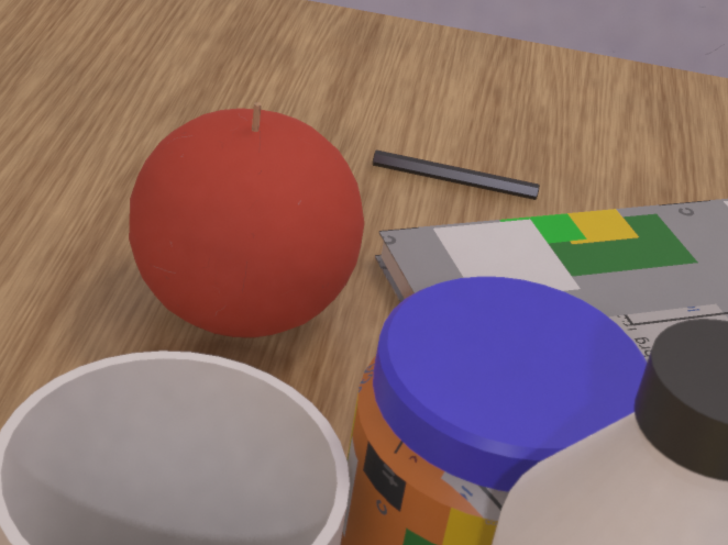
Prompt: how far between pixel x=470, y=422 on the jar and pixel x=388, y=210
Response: 263 millimetres

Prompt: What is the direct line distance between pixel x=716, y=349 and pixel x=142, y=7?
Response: 503 millimetres

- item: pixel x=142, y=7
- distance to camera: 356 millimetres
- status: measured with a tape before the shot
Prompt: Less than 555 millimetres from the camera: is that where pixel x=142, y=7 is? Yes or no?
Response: Yes

